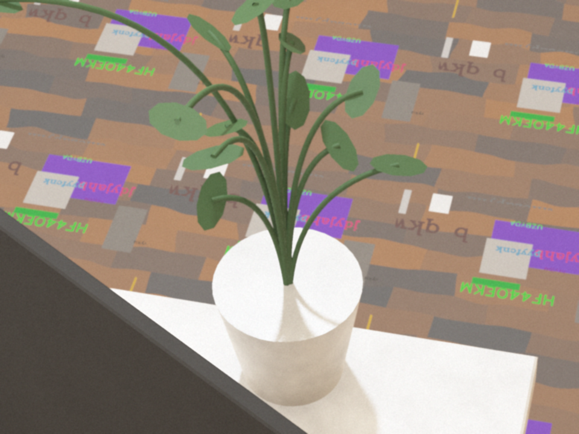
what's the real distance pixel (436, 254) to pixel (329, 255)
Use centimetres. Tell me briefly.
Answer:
Approximately 129 centimetres.
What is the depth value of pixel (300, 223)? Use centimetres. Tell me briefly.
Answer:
Somewhere near 257.3 centimetres.
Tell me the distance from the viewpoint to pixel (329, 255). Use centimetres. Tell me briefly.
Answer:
124.4 centimetres, roughly.
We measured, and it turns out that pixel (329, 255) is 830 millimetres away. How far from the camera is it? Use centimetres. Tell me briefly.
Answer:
83 centimetres, going by the figure you gave.
